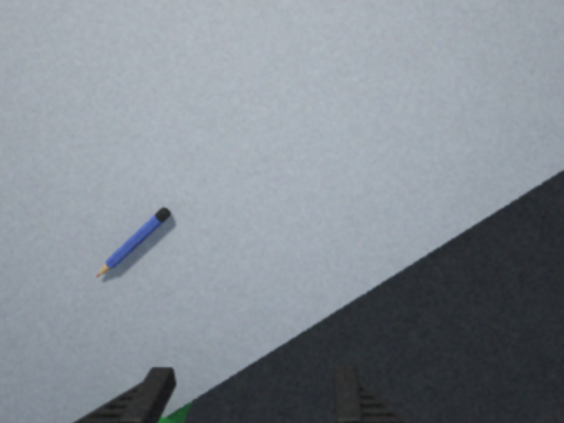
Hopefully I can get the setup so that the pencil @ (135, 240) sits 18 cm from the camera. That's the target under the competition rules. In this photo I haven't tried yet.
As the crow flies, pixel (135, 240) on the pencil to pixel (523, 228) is 114.8 cm.
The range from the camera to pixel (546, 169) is 32 cm.
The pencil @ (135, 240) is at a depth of 37.7 cm.
